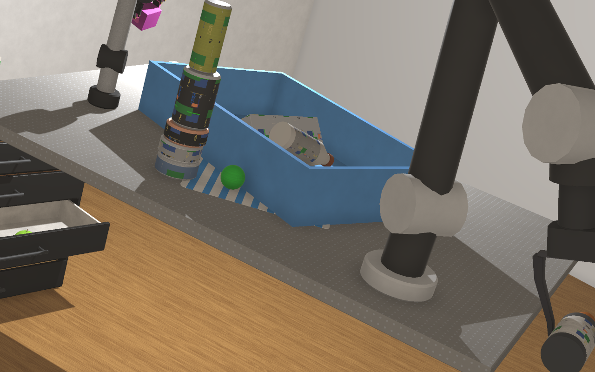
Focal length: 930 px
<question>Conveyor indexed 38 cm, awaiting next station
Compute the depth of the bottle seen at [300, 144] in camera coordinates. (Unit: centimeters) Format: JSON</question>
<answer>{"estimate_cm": 188}</answer>
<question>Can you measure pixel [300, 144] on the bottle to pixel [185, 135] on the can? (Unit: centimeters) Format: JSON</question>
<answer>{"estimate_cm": 25}</answer>
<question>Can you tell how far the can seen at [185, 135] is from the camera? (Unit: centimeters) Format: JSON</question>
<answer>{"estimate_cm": 178}</answer>
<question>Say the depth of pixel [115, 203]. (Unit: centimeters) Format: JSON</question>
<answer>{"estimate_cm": 399}</answer>
